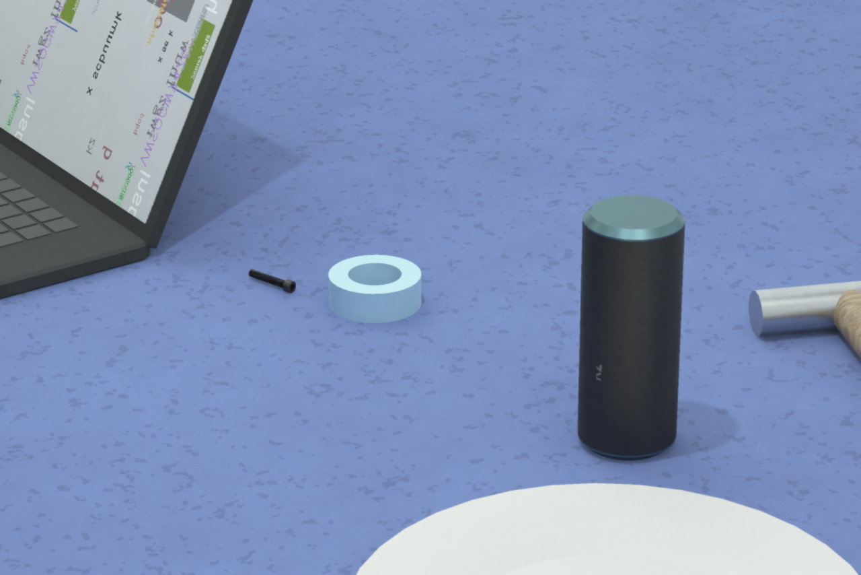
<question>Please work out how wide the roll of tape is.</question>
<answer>0.05 m</answer>
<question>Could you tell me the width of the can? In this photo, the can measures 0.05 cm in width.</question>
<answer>About 0.05 m, going by the photo. Is 0.05 cm a typo?</answer>
